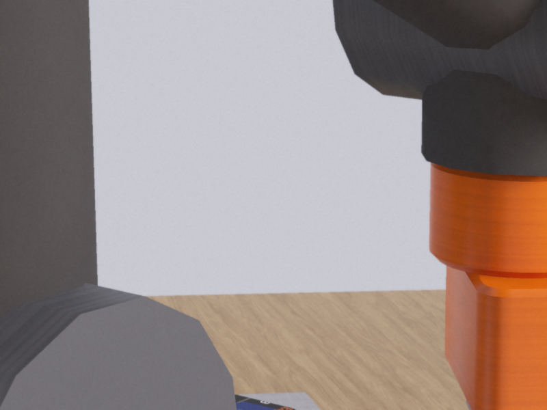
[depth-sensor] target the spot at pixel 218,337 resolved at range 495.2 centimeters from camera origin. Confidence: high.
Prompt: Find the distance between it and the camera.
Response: 495.2 centimeters

